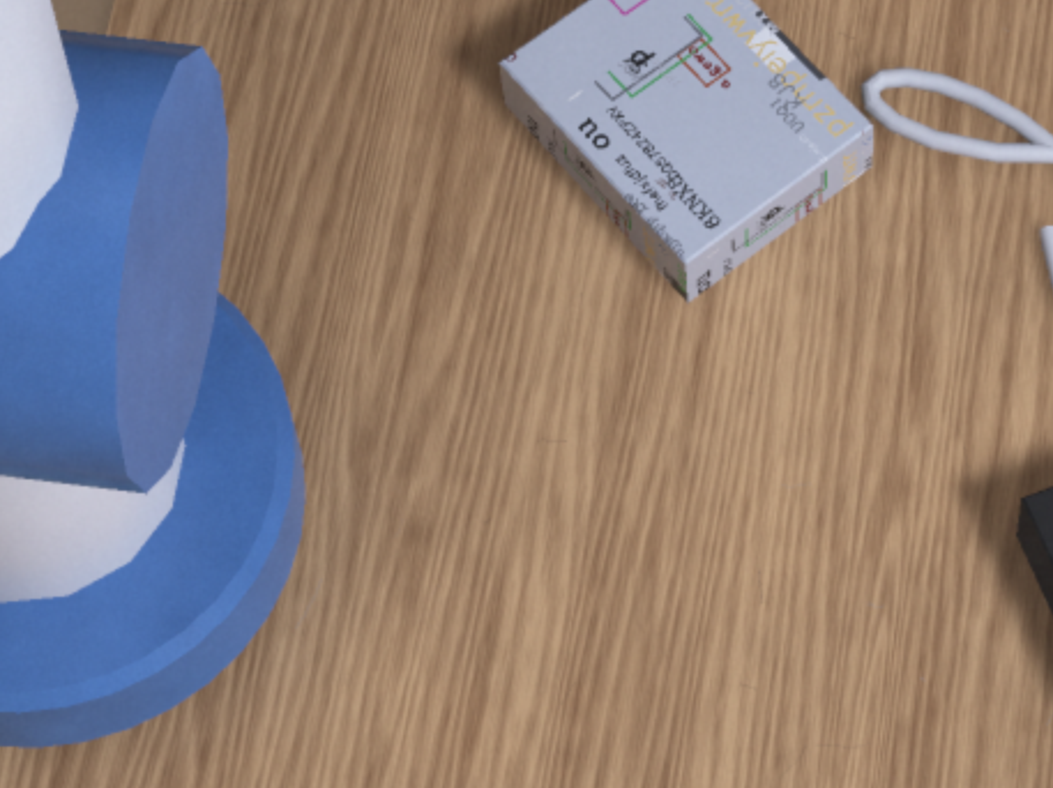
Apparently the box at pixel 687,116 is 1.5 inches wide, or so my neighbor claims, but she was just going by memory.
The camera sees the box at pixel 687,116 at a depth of 43.6 inches.
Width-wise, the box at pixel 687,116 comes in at 3.5 inches.
